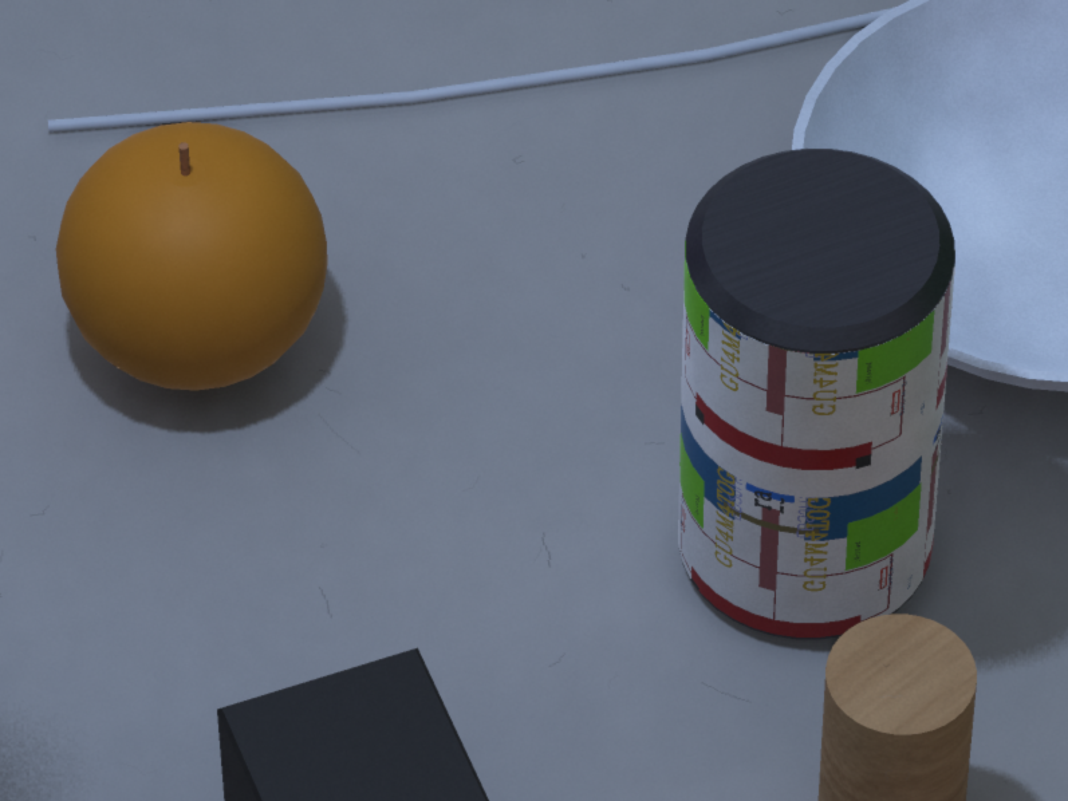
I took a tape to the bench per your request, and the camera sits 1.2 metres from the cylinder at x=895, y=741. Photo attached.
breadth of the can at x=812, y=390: 0.06 metres
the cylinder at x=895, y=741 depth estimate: 1.2 metres
